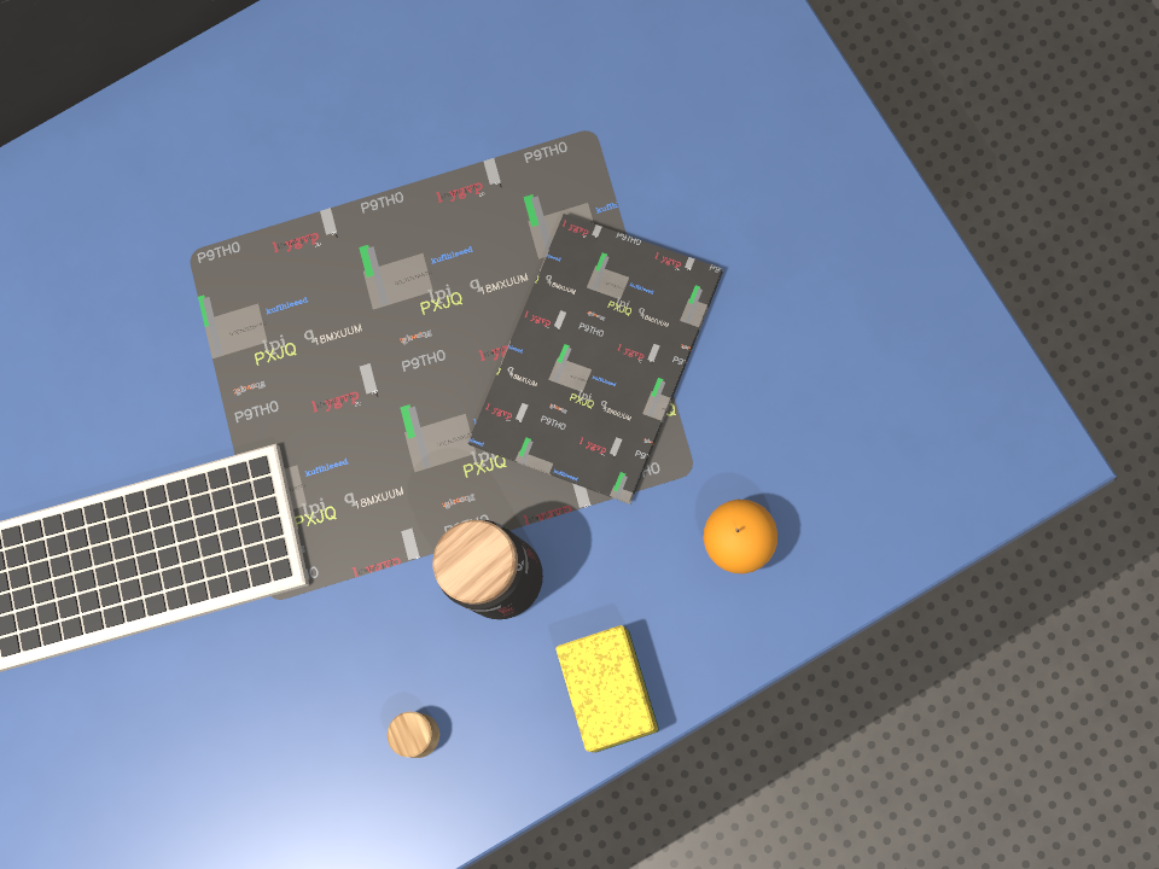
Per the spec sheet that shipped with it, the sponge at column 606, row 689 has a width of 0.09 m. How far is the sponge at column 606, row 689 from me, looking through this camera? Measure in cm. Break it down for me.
Physical span = 9.0 cm (your figure)
Edges: (571, 699), (643, 678)
Span in pixels = sqrt((643 - 571)^2 + (699 - 678)^2) = 75 px
Focal length: about 1770 px
Distance from the camera = focal length * physical span / span in pixels = 1770 * 9.0 / 75 = 212.4 cm
